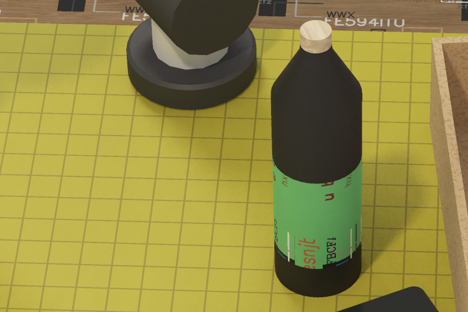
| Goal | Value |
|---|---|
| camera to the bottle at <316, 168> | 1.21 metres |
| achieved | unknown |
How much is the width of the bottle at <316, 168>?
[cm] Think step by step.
Distance from the camera ≈ 284.9 cm
Edge pixels: (272, 158), (361, 158)
Apparent span = 361 - 272 = 89 px
Focal length ≈ 2940 px
Physical span = distance from the camera * apparent span / focal length = 284.9 * 89 / 2940 = 8.6 cm
